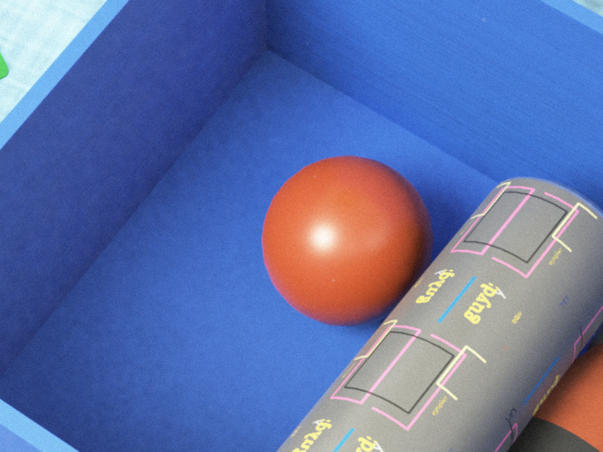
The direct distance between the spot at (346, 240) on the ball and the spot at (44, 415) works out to 12 centimeters.
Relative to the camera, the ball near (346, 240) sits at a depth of 57.1 centimeters.
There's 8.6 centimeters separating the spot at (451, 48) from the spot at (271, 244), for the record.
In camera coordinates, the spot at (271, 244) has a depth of 58.3 centimeters.
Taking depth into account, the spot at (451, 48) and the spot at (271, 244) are 8.6 centimeters apart.
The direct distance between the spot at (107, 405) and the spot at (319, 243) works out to 9.4 centimeters.
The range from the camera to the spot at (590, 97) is 55.9 centimeters.
